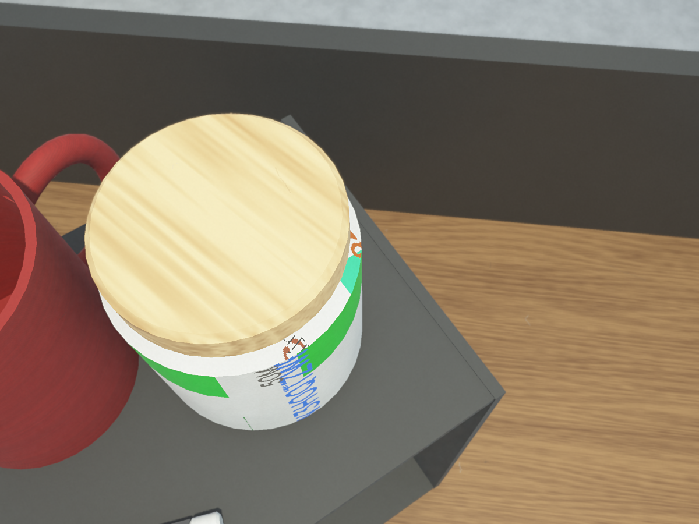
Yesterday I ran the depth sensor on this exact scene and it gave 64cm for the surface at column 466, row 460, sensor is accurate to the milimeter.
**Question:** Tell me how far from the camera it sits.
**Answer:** 64cm

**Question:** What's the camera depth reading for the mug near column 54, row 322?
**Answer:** approx. 25.3cm

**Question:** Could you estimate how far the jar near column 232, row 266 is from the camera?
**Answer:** approx. 23cm

